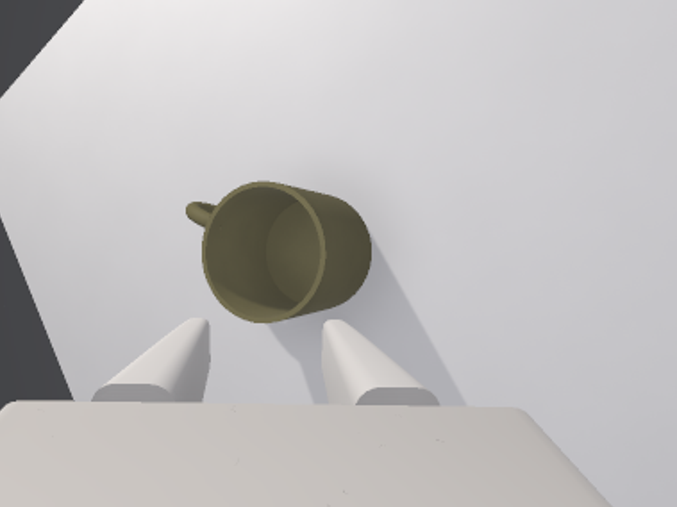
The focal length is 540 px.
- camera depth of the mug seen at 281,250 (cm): 37.7
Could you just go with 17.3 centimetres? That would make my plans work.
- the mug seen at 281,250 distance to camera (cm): 37.7
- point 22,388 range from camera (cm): 165.1
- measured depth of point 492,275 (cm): 33.1
